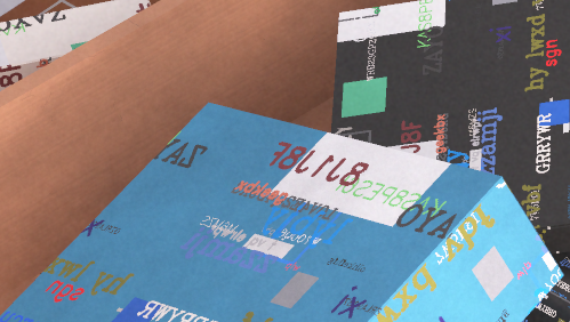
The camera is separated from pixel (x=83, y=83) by 1.93 metres.
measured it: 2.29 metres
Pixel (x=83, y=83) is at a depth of 2.29 metres.
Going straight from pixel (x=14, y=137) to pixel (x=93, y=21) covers 0.14 metres.
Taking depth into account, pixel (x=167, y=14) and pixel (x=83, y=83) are 0.07 metres apart.
